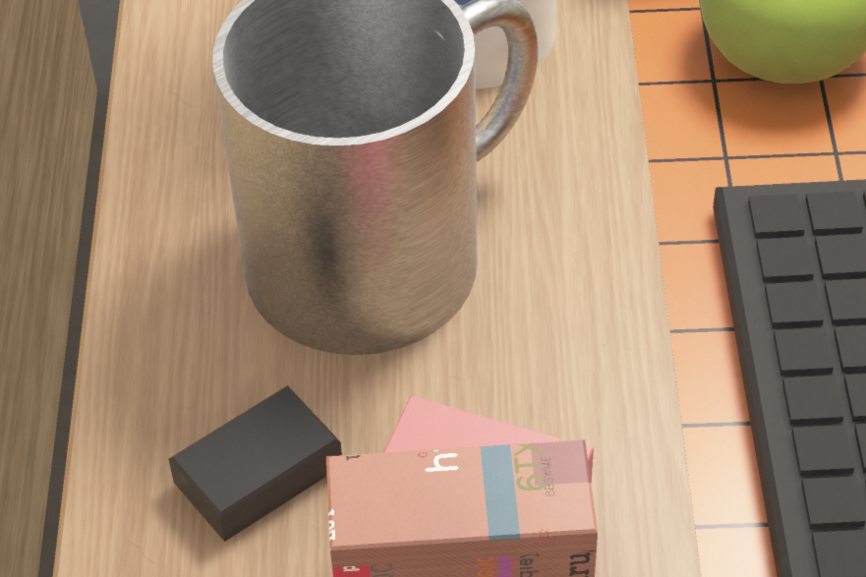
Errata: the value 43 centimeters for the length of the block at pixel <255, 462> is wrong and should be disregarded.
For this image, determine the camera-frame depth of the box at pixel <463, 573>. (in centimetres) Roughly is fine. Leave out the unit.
53
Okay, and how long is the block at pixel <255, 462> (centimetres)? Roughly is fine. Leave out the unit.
5
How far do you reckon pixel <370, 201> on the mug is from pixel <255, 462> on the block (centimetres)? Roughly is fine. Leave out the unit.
9
